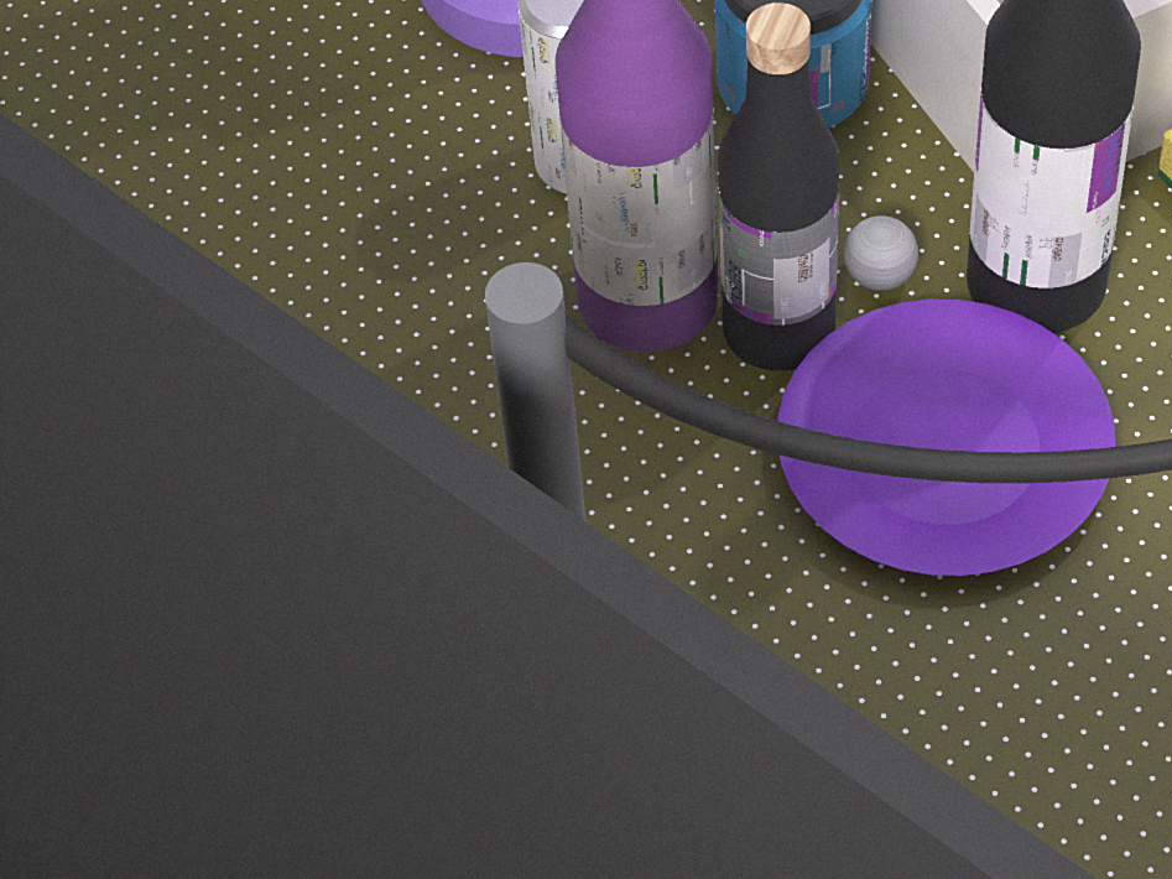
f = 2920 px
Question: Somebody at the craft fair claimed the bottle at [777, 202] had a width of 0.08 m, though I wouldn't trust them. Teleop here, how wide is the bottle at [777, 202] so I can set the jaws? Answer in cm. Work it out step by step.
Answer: Distance ~ 143.6 cm
Endpoints: (719, 186), (838, 186)
Apparent span = 838 - 719 = 119 px
Actual span = distance * apparent span / focal length = 143.6 * 119 / 2920 = 5.9 cm
